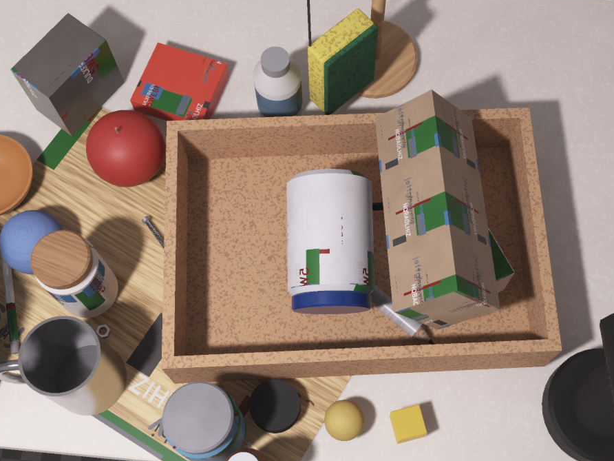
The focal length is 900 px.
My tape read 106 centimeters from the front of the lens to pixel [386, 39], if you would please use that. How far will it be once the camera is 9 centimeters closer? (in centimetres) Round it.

97 centimeters

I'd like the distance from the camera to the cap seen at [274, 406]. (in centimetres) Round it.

91 centimeters

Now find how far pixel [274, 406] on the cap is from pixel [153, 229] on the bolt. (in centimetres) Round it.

24 centimeters

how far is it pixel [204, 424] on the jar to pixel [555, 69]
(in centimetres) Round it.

59 centimeters

